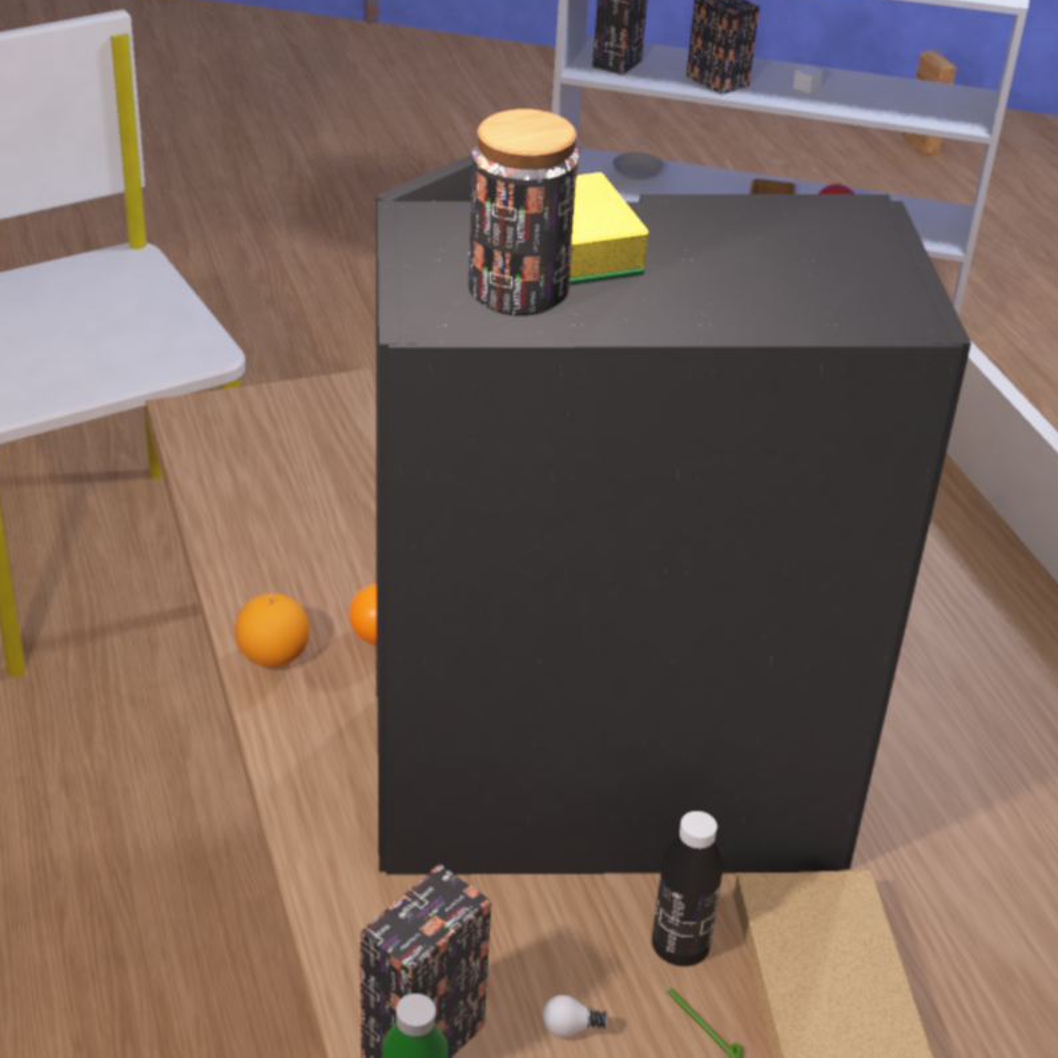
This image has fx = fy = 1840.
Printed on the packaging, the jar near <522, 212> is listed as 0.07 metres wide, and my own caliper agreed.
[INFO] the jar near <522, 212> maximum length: 0.14 metres
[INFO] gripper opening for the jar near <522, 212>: 0.07 metres
